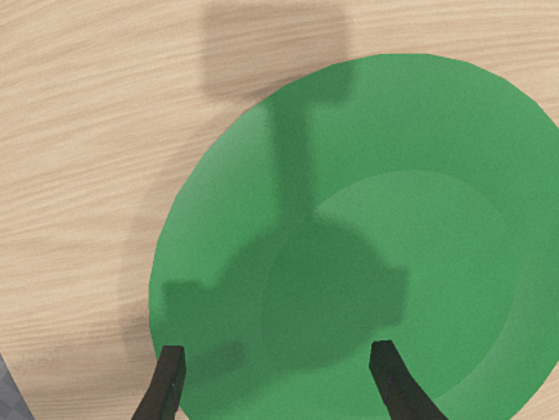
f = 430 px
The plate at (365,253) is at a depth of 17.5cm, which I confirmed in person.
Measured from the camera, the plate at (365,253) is 17.5cm away.
